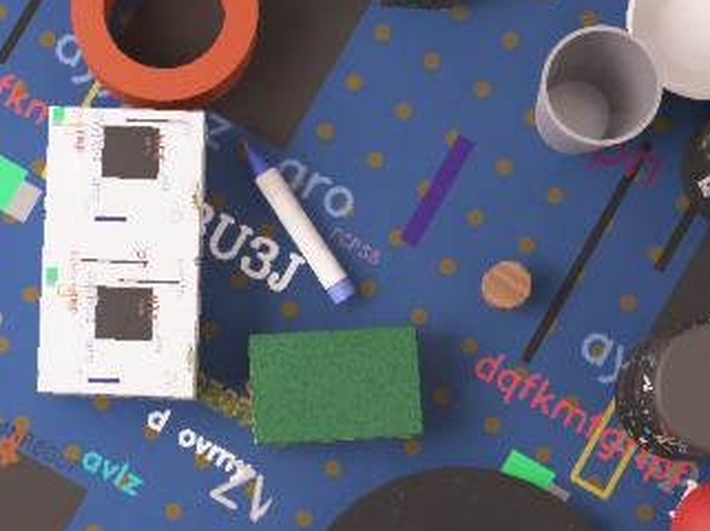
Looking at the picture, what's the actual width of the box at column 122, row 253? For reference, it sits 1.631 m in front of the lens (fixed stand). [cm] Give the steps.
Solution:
Distance from the camera = 163.1 cm, as given
Edge pixels: (45, 250), (199, 256)
Span in the image = sqrt((199 - 45)^2 + (256 - 250)^2) = 154 px
Focal length: about 2040 px
Real span = distance from the camera * span in the image / focal length = 163.1 * 154 / 2040 = 12.3 cm
